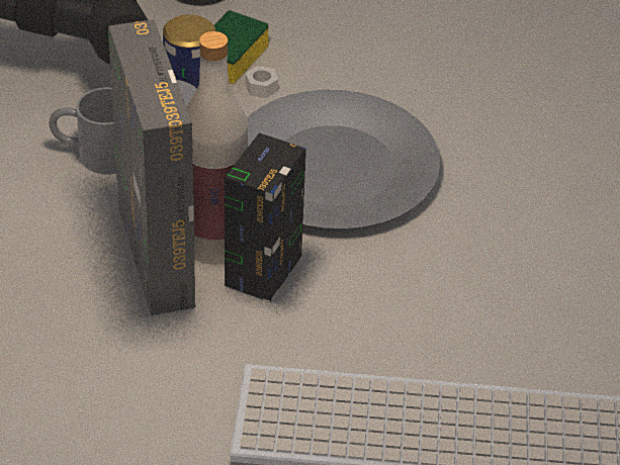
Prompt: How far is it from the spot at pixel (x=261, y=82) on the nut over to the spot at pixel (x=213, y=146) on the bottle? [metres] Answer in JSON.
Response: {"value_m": 0.36}

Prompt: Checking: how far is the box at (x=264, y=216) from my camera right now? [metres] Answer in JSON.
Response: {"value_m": 1.91}

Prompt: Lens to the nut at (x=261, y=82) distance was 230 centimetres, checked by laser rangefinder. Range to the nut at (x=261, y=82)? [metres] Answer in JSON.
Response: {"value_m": 2.3}

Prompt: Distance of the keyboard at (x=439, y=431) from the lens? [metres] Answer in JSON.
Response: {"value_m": 1.88}

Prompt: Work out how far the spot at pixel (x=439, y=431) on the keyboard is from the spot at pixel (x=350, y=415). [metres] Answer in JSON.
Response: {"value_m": 0.1}

